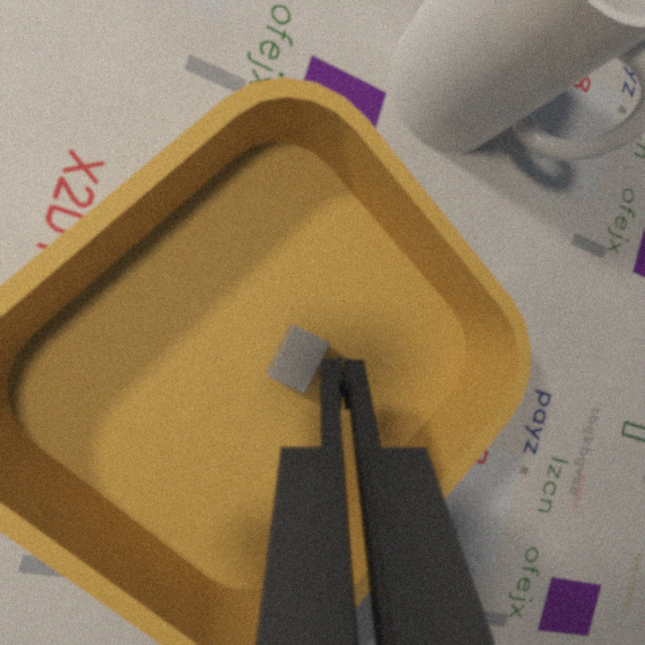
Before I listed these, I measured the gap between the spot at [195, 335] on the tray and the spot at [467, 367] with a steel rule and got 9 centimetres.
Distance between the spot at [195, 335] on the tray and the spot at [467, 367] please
9 centimetres
